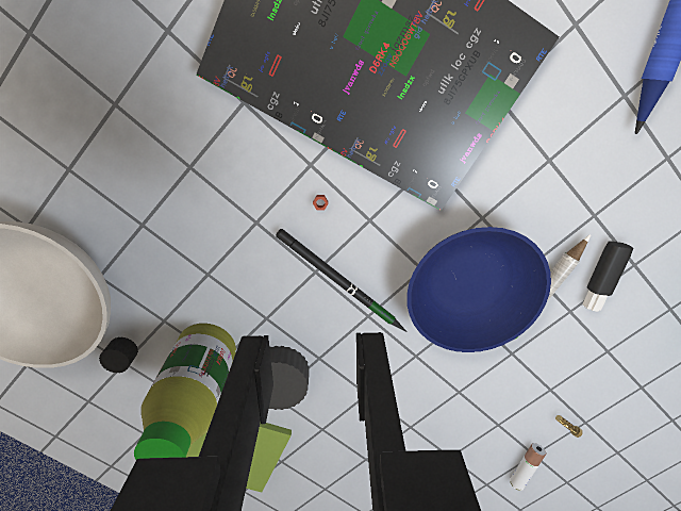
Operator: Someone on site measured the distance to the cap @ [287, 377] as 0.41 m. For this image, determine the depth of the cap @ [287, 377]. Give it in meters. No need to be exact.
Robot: 0.41 m
